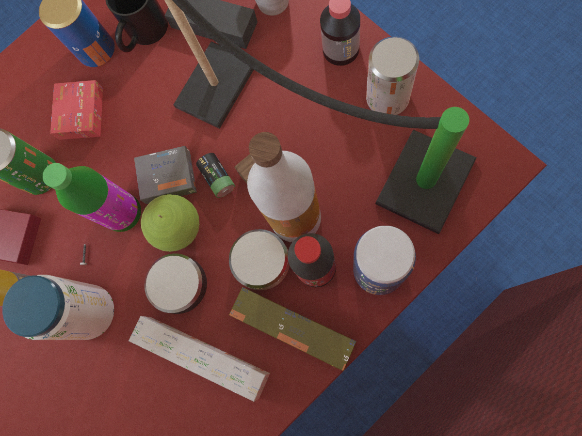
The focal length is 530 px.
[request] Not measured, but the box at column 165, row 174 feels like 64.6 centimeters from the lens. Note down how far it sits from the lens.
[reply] Approximately 80.4 centimeters.
